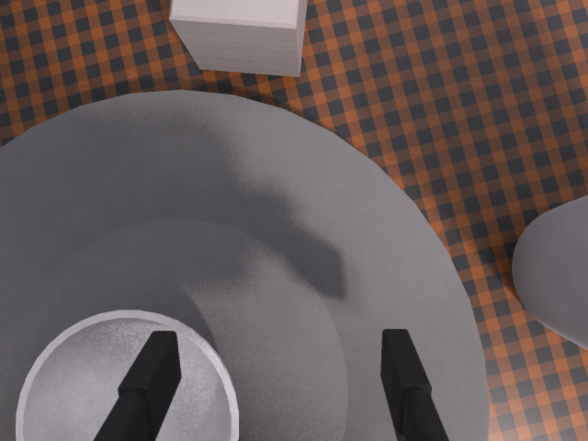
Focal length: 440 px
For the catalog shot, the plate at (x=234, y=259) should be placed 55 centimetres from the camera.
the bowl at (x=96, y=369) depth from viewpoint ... 19 centimetres
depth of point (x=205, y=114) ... 19 centimetres
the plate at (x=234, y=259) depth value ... 20 centimetres
